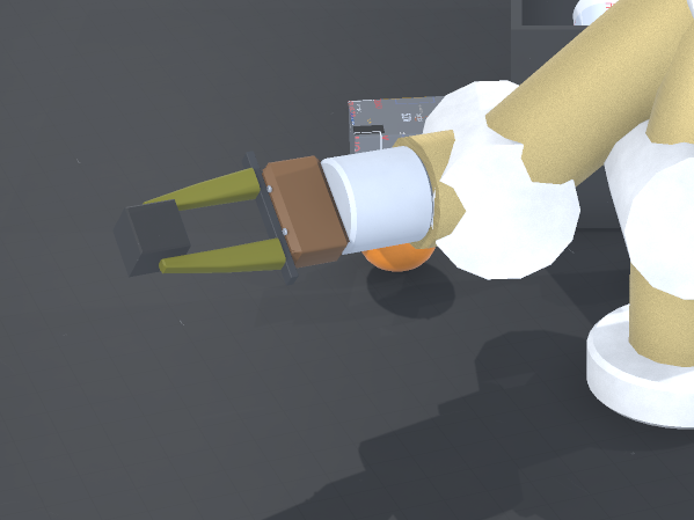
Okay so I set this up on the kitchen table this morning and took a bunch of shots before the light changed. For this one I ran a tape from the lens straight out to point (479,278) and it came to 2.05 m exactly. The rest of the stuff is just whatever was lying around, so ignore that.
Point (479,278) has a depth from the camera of 2.05 m.
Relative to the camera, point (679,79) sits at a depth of 1.77 m.
